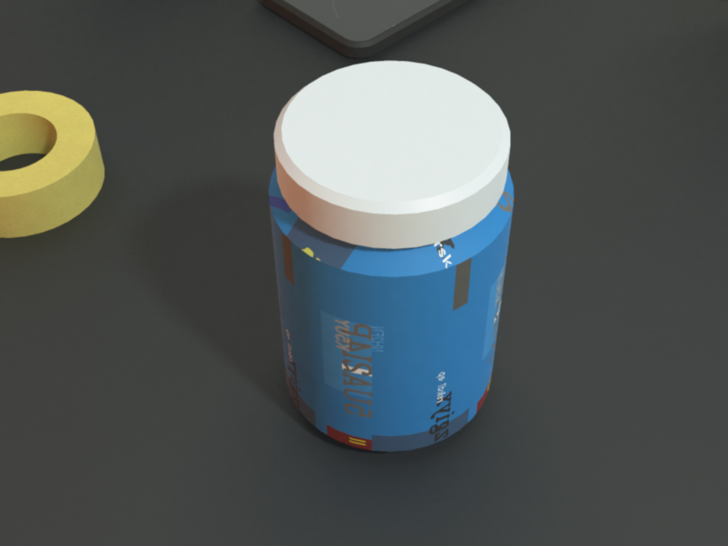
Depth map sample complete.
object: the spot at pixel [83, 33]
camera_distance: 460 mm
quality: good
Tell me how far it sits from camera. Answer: 460 mm
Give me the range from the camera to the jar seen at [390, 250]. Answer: 255 mm
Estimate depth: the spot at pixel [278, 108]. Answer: 424 mm
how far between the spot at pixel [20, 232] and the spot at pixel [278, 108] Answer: 110 mm
